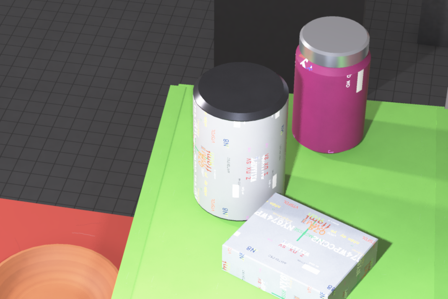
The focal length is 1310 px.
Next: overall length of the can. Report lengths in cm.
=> 12.6 cm
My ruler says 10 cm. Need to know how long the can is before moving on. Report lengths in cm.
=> 10 cm
